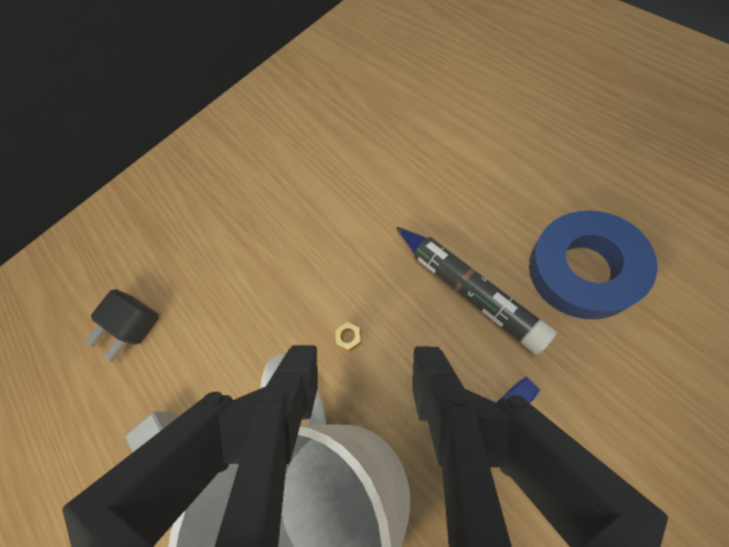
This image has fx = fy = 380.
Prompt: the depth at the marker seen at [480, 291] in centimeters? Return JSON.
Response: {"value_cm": 23.5}

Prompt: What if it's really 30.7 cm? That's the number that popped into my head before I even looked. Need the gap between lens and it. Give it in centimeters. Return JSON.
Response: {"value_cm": 23.5}

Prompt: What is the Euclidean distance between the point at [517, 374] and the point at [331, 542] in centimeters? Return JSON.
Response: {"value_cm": 14.5}

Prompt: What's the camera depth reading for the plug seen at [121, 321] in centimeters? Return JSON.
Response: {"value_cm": 26.6}

